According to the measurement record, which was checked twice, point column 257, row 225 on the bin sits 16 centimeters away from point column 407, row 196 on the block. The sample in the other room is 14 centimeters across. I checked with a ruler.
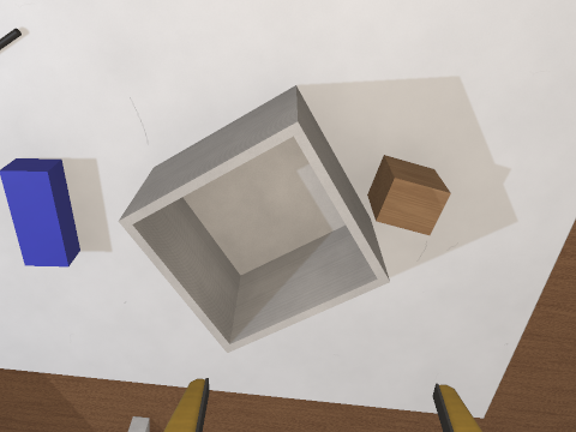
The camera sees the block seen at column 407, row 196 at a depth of 44 centimeters.
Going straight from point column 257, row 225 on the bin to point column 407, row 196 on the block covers 16 centimeters.
